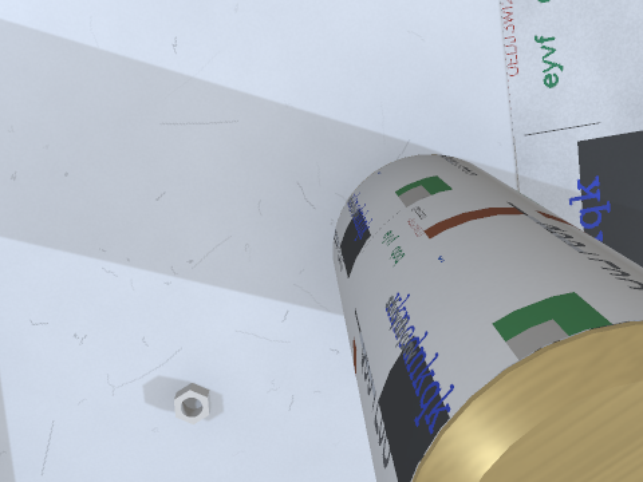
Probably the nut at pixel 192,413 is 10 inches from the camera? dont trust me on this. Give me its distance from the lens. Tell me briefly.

Looks like 8.3 inches.

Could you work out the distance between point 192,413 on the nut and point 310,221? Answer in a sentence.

It comes to 2.6 inches.

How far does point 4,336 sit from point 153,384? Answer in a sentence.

That's roughly 1.7 inches.

